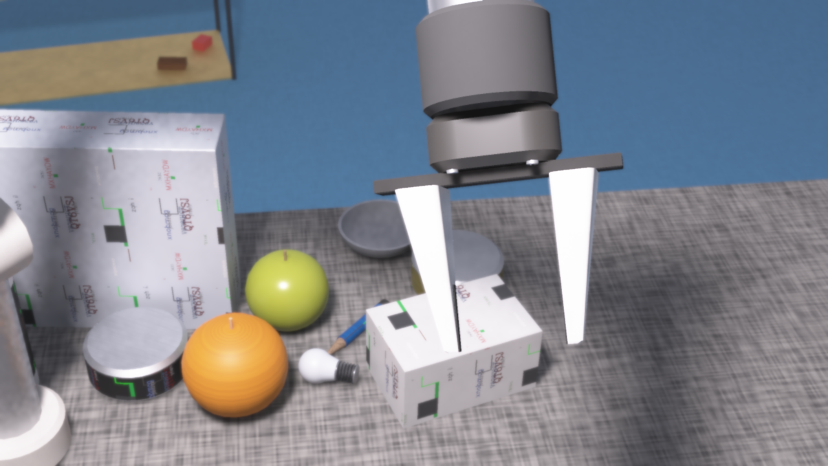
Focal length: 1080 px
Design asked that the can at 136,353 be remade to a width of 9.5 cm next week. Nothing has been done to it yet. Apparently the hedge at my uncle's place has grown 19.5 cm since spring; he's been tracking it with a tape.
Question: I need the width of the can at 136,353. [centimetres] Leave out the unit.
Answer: 8

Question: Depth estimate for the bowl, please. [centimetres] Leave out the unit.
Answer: 107.3

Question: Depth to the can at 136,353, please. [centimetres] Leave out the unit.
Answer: 87.8

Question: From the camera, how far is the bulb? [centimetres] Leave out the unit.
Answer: 88.8

